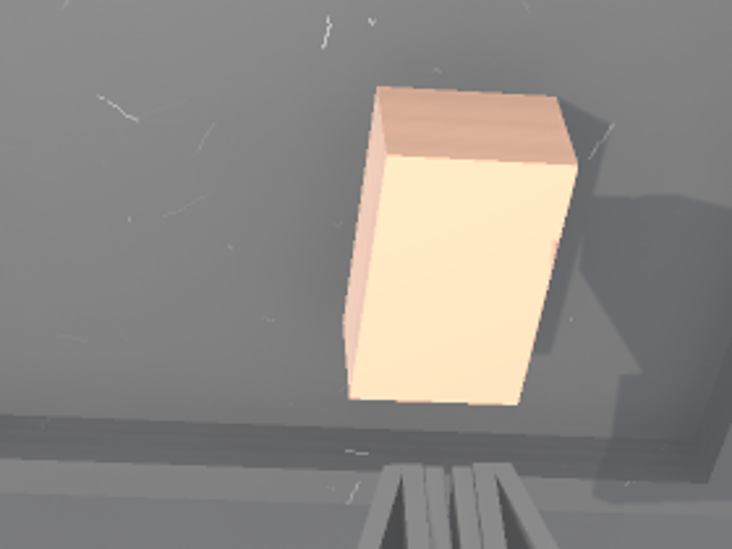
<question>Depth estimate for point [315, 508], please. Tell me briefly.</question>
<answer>Somewhere near 8.8 inches.</answer>
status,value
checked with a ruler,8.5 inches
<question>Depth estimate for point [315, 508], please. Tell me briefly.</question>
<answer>I'll go with the given 8.5 inches.</answer>
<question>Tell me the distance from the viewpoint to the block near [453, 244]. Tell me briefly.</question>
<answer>It's 6.3 inches away.</answer>
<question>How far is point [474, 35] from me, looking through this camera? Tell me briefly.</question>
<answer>6.2 inches from the camera.</answer>
